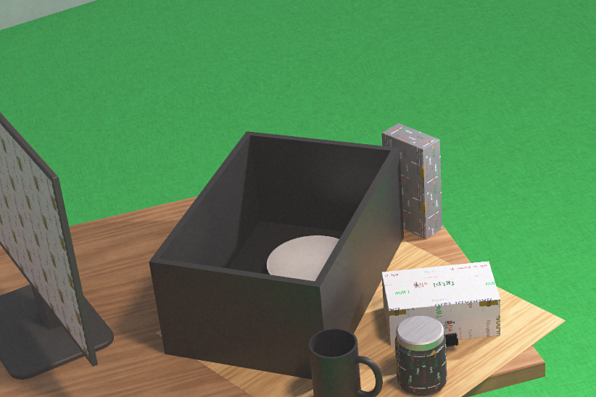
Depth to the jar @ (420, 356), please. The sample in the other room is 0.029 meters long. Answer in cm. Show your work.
Real size ~ 11.0 cm
Endpoints: (419, 316), (422, 395)
Size in the image = sqrt((422 - 419)**2 + (395 - 316)**2) = 79 px
Focal length ~ 1410 px
Distance = focal length * real size / size in the image = 1410 * 11.0 / 79 = 196.3 cm
